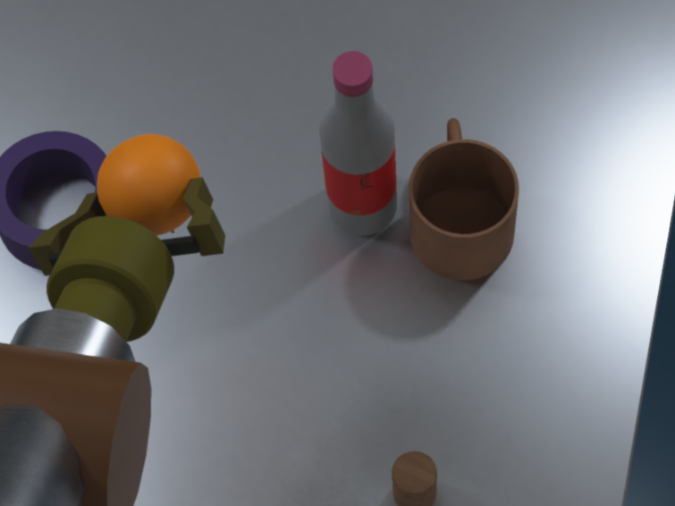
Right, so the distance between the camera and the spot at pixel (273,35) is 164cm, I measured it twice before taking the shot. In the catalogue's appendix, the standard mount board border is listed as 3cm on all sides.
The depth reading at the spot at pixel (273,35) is 164cm.
